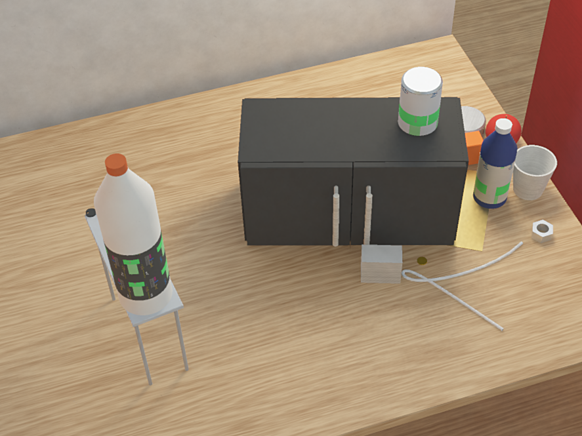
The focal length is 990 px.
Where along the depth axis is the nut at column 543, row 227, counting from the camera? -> 1.97m
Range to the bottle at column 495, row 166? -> 1.92m
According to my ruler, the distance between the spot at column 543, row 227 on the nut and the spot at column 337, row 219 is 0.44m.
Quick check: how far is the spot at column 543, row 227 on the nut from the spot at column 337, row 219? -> 0.44m
